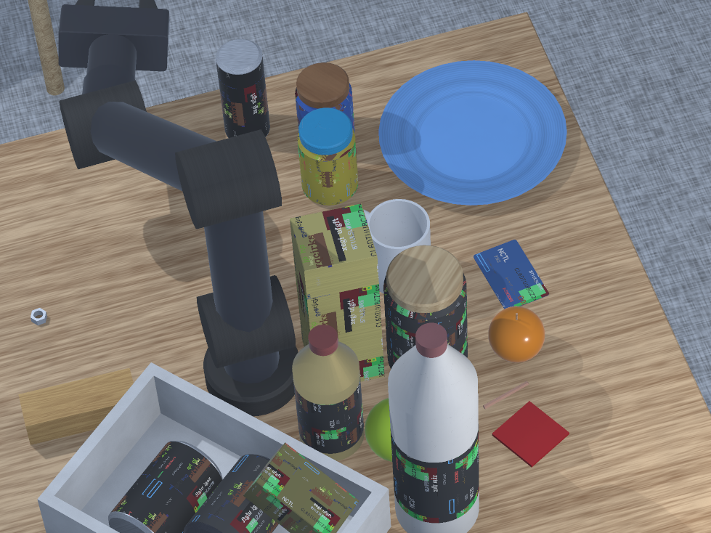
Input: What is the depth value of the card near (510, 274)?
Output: Approximately 9.6 feet.
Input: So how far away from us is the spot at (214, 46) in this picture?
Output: Approximately 13.4 feet.
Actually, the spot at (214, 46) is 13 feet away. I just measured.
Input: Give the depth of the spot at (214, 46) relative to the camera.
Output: The answer is 13 feet.
